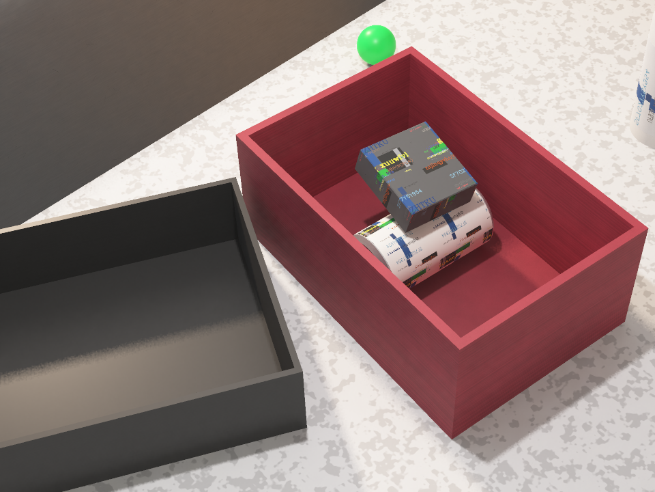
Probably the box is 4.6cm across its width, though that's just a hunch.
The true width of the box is 7.7cm.
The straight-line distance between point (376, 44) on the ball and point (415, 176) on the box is 28.3cm.
